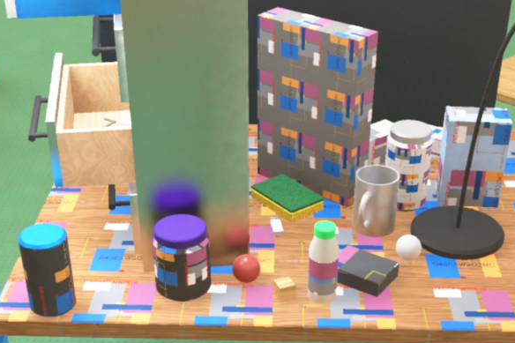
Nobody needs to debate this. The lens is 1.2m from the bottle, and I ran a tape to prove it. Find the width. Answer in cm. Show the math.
Distance from the camera ≈ 120.0 cm (as stated)
Edges: (308, 261), (337, 262)
Size in pixels = √((337 − 308)² + (262 − 261)²) = 29 px
Focal length ≈ 870 px
Physical size = distance from the camera × size in pixels ÷ focal length = 120.0 × 29 ÷ 870 = 4.0 cm
